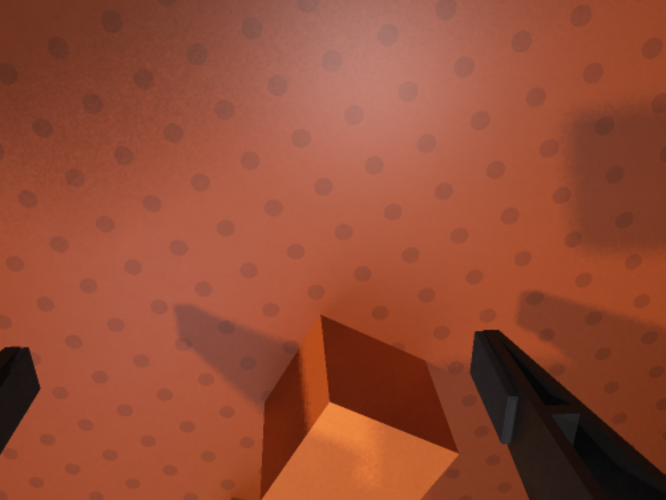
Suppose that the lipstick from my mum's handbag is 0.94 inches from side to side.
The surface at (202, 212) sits 5.2 inches from the camera.
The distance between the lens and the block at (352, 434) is 4.8 inches.
